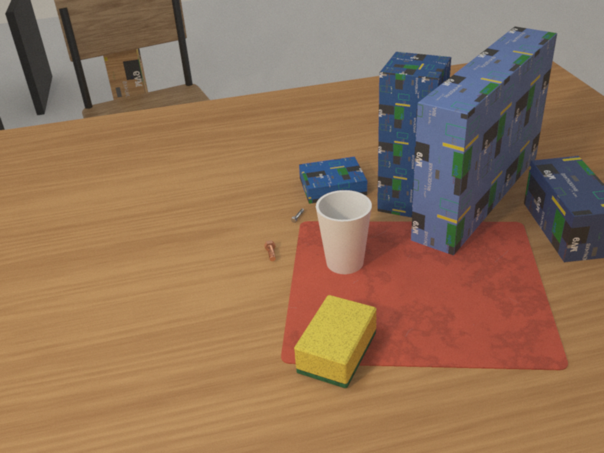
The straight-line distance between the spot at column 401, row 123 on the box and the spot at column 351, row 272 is 8 inches.
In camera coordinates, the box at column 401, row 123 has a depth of 33 inches.
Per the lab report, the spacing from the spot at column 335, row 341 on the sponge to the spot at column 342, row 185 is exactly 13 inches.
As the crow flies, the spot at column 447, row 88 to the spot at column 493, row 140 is 4 inches.
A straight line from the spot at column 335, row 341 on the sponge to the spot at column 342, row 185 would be 13 inches long.
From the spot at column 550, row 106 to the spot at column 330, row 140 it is 16 inches.
